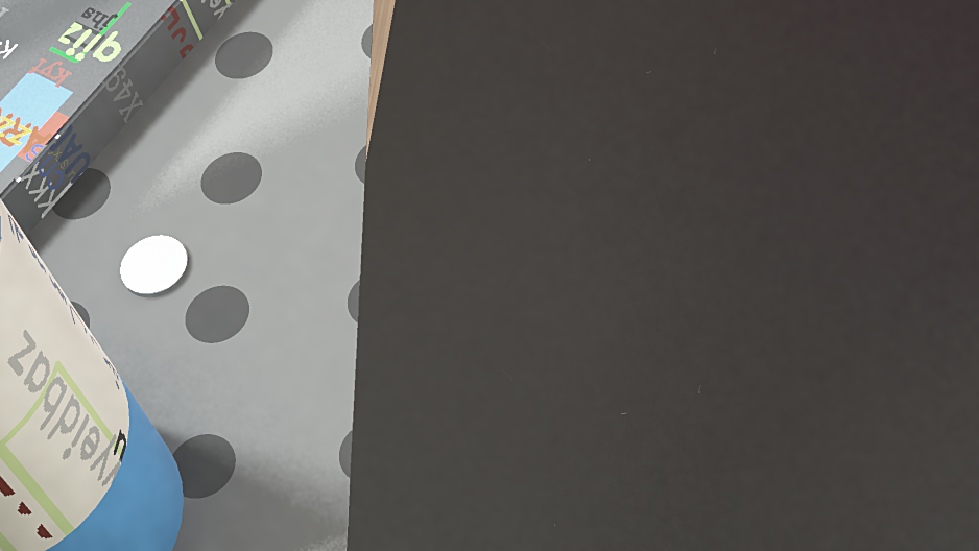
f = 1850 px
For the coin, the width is 0.02 metres.
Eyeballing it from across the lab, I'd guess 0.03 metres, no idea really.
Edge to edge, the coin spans 0.02 metres.
